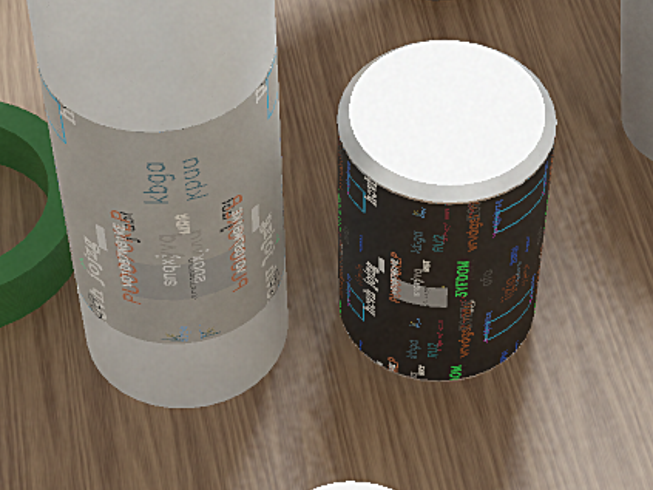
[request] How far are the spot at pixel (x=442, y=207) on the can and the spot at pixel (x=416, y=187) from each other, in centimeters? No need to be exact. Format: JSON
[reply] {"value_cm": 1}
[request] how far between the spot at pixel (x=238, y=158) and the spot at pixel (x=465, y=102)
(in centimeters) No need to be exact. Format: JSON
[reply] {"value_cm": 9}
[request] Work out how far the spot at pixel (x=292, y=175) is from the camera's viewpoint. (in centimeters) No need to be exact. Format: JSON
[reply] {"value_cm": 80}
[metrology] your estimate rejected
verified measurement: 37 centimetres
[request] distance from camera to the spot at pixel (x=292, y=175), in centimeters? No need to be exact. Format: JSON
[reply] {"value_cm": 37}
